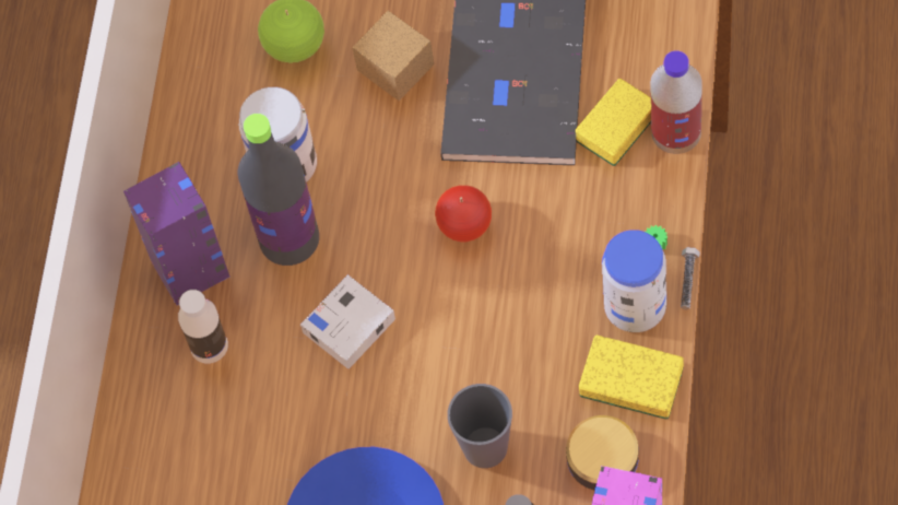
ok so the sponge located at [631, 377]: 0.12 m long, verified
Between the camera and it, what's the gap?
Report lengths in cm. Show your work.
Real span: about 12.0 cm, as given
Edge pixels: (585, 365), (676, 388)
Span in the image = sqrt((676 - 585)^2 + (388 - 365)^2) = 94 px
Focal length: about 2720 px
Distance from the camera = focal length * real span / span in the image = 2720 * 12.0 / 94 = 347.2 cm
